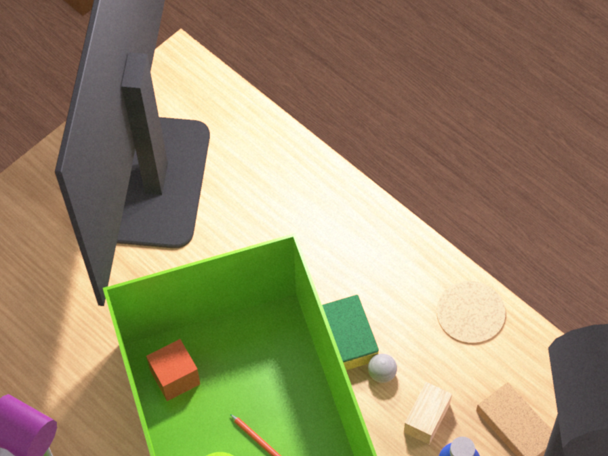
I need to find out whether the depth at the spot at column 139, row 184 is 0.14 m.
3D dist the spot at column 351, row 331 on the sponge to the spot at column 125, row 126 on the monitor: 0.41 m
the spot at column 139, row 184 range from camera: 2.07 m
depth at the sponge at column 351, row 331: 1.92 m
